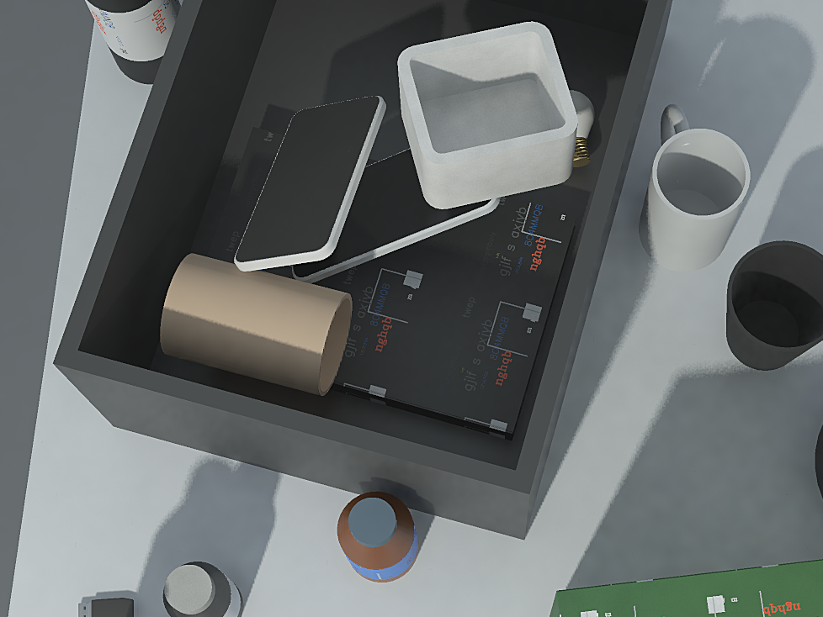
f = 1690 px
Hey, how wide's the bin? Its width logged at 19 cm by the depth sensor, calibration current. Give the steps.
Physical size ≈ 19.0 cm (given)
There's nothing to calculate: the width is 19.0 cm.
